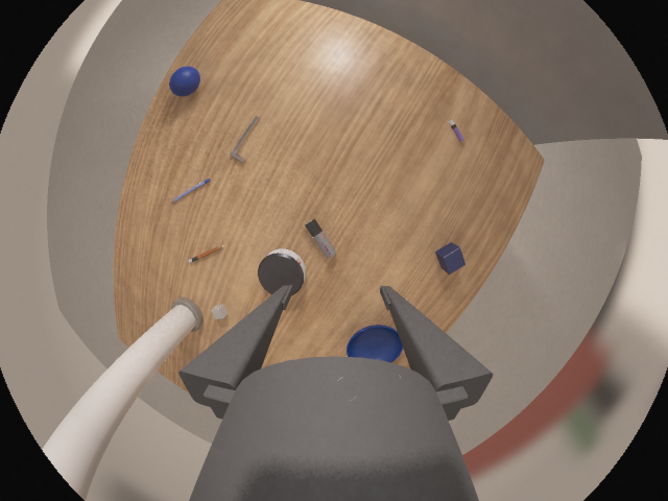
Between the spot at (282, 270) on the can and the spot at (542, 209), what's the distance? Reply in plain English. About 81.5 inches apart.
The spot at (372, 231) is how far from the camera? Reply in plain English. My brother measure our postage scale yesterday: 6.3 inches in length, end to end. 15.1 inches.
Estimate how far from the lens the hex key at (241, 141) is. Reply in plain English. Around 13.2 inches.
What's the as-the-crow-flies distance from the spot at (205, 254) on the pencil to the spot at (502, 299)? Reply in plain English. 80.6 inches or so.
